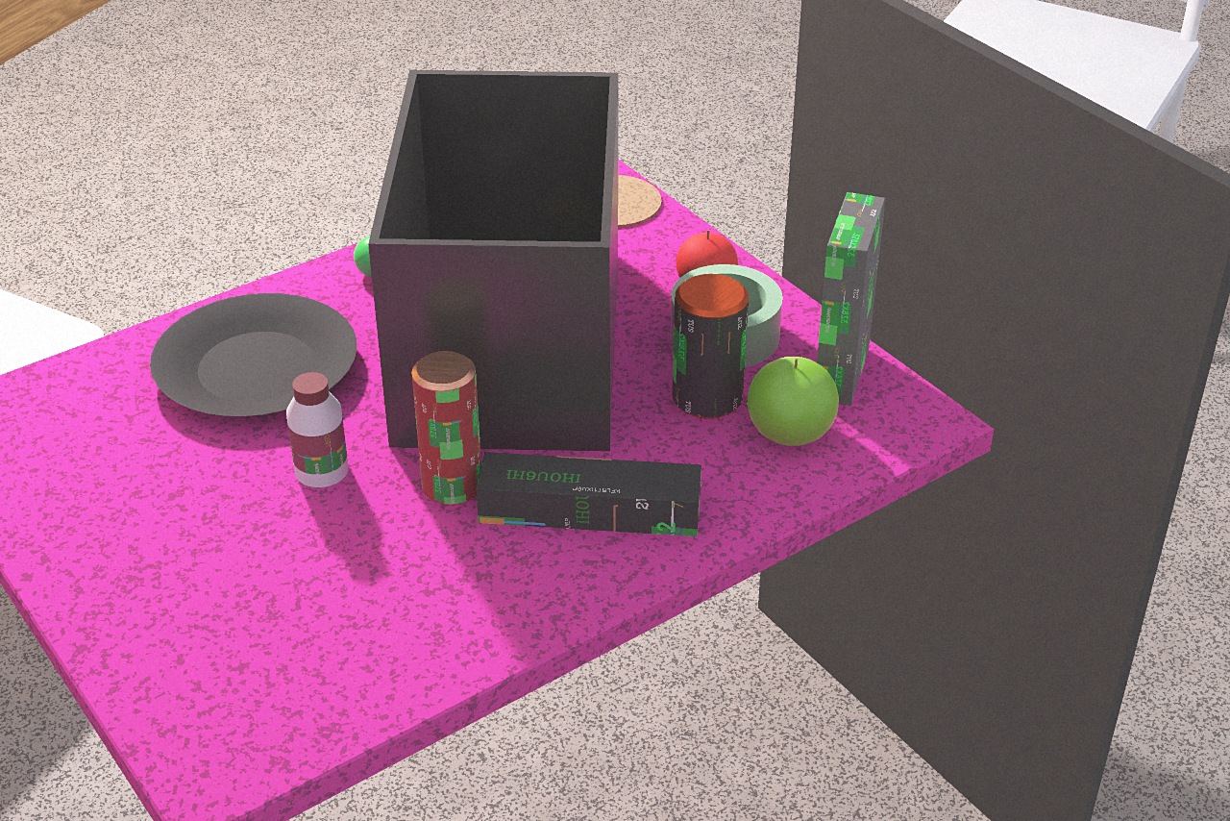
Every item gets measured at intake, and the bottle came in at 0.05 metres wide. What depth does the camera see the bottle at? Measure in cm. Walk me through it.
Actual span ≈ 5.0 cm, as given
Edges: (290, 433), (343, 425)
Span in the image = √((343 - 290)² + (433 - 425)²) = 54 px
Focal length ≈ 1790 px
Distance = focal length × actual span / span in the image = 1790 × 5.0 / 54 = 165.7 cm
